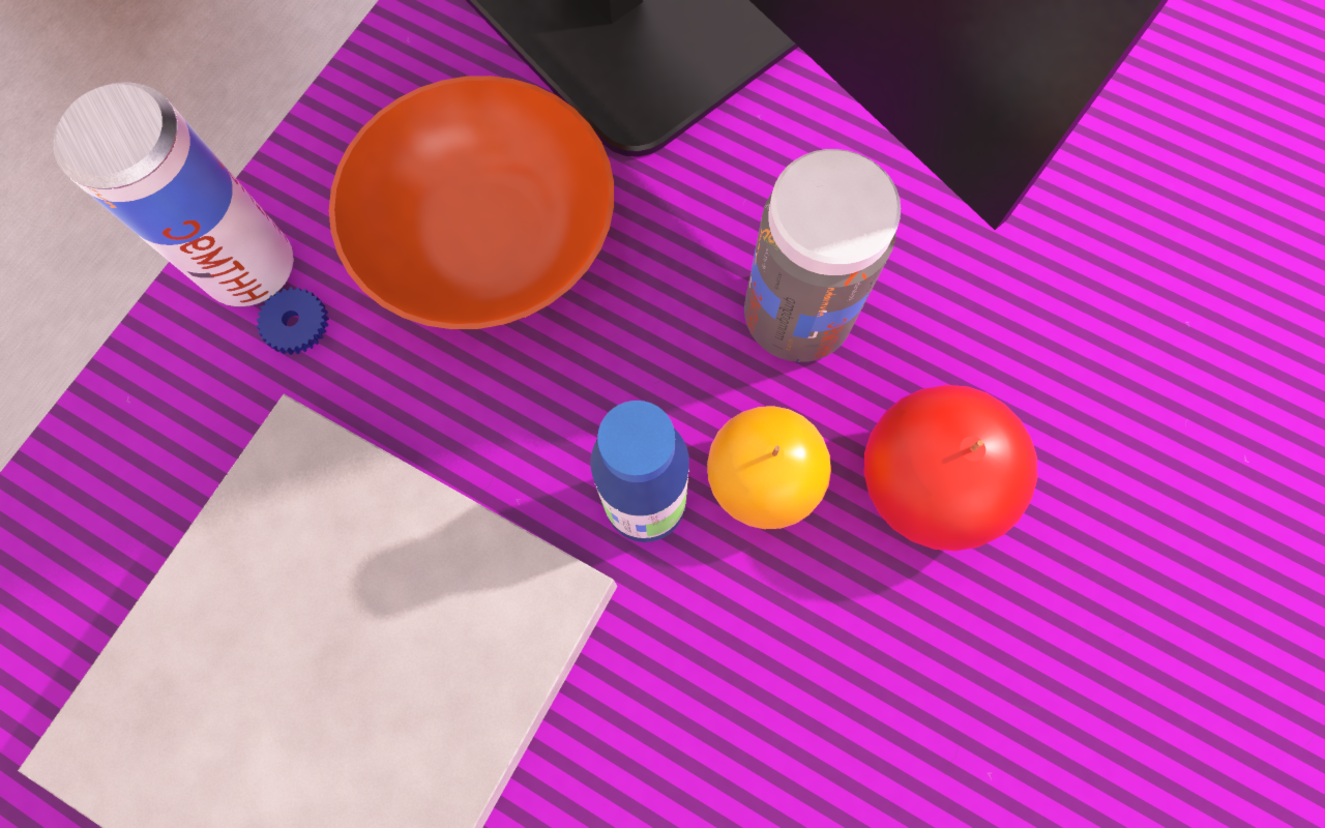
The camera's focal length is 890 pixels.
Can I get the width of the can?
5.1 centimetres.
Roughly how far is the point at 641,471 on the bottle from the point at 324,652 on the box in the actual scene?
19 centimetres.
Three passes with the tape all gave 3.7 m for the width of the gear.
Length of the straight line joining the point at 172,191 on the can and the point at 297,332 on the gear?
11 centimetres.
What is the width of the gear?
3.7 m can't be right. It looks like about 3.7 centimetres.
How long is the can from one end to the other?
13.4 centimetres.
